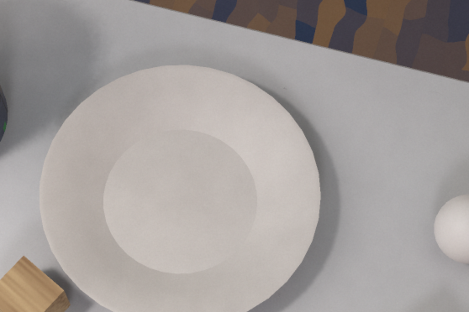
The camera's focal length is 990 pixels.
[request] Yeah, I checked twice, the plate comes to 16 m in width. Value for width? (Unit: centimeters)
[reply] About 16 cm, going by the photo. Is 16 m a typo?
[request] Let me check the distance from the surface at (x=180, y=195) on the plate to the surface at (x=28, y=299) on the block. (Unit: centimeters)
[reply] Approx. 11.1 cm
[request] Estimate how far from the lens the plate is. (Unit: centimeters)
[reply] Approx. 58.3 cm
